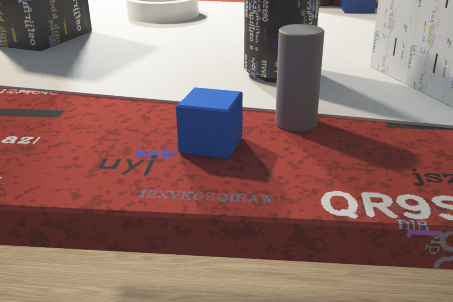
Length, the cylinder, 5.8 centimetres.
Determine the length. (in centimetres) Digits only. 5.8
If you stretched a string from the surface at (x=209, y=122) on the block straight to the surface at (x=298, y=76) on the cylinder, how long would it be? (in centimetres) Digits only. 5.7
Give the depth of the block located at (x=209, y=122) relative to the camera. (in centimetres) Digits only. 24.4
